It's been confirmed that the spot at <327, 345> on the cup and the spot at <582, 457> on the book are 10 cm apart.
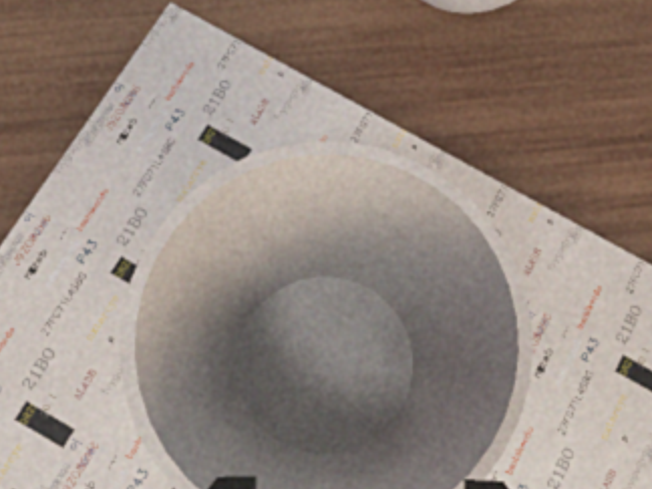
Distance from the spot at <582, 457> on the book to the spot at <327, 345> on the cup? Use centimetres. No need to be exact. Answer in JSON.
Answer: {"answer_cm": 10}
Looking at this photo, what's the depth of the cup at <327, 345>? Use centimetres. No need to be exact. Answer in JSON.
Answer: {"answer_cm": 27}
